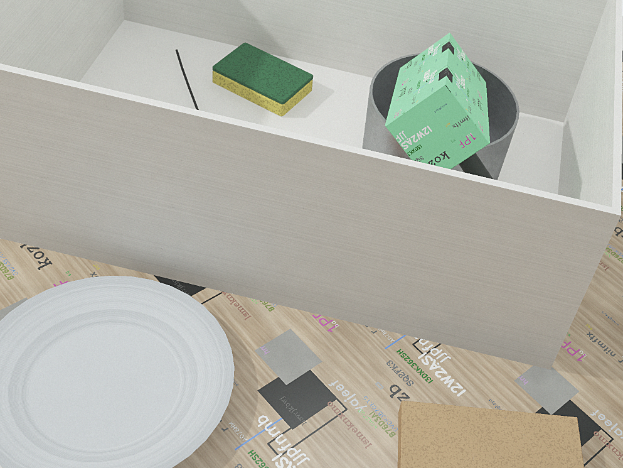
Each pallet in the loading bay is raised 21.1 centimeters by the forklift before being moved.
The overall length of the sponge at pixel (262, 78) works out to 11 centimeters.
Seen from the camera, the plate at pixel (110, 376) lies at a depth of 83 centimeters.
